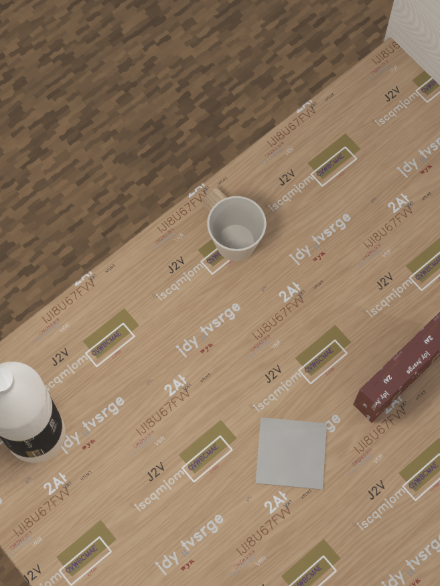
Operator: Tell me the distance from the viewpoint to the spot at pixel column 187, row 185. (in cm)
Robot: 295 centimetres
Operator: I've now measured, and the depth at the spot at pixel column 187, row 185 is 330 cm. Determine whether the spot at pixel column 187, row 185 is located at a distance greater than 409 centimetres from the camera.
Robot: nope
